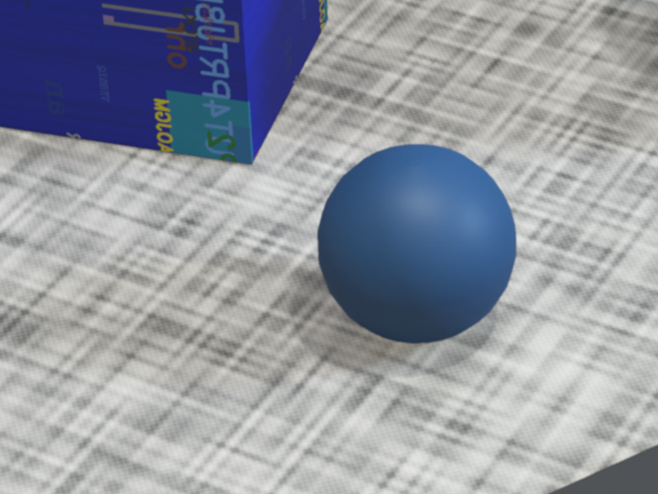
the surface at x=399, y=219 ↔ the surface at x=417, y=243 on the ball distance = 0.6 centimetres
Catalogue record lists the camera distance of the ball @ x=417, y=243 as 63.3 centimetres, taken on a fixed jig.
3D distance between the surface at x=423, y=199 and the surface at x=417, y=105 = 9.9 centimetres
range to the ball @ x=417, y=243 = 63.3 centimetres
